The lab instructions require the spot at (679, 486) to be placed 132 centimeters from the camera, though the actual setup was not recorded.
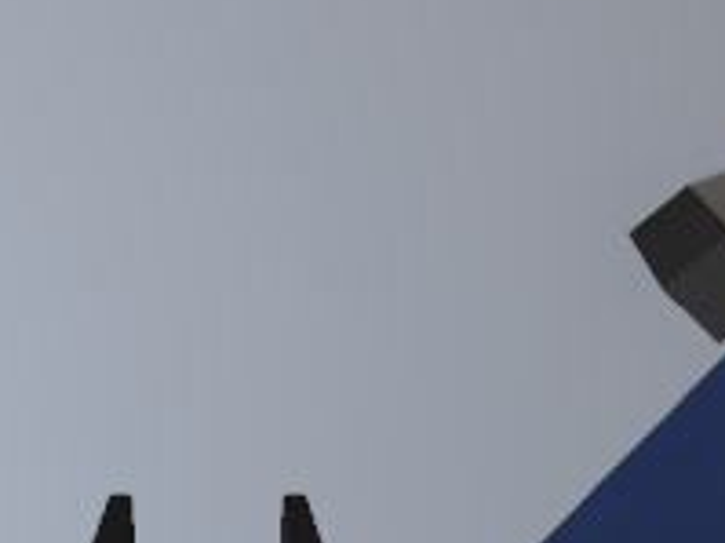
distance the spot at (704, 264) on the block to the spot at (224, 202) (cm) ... 15
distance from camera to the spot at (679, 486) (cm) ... 166
